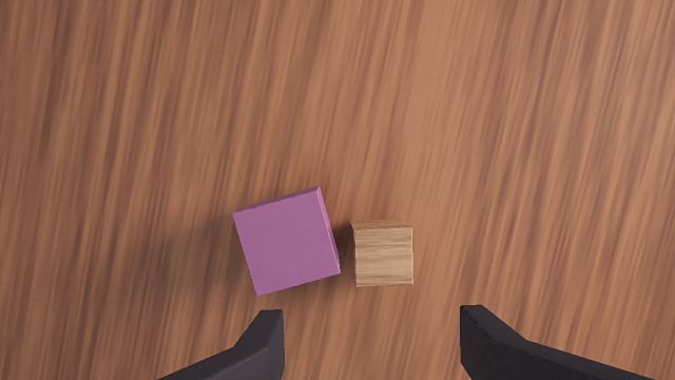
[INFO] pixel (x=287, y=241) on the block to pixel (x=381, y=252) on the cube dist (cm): 4.9
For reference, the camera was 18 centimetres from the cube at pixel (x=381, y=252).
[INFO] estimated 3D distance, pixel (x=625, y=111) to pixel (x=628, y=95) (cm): 0.9
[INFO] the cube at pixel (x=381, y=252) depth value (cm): 18
